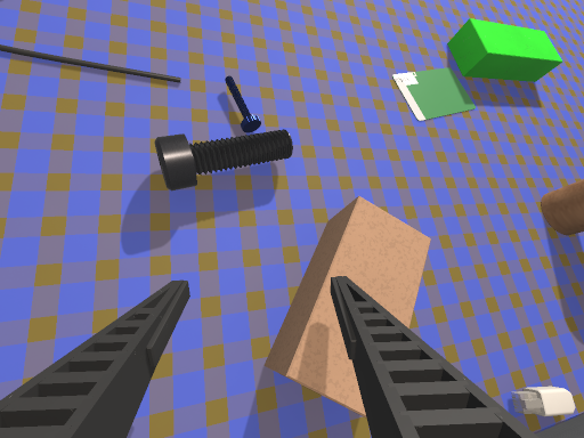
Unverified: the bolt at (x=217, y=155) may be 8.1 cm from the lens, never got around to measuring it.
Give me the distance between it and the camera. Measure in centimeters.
17.5

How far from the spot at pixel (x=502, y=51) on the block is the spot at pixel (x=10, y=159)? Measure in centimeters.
41.7

